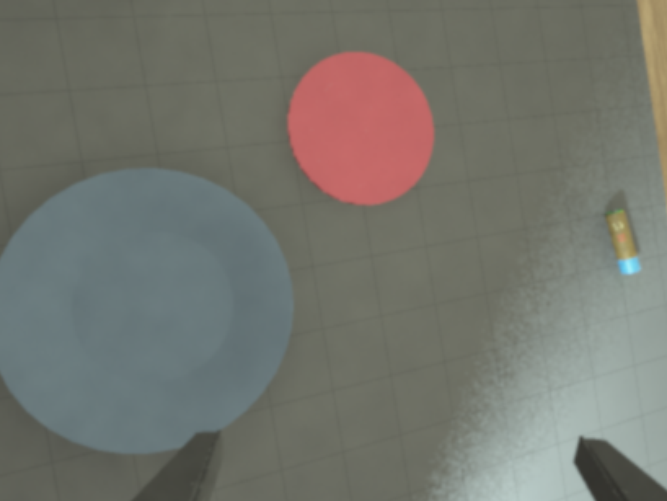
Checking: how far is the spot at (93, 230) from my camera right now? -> 0.28 m
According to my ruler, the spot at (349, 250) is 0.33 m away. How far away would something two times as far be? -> 0.66 m
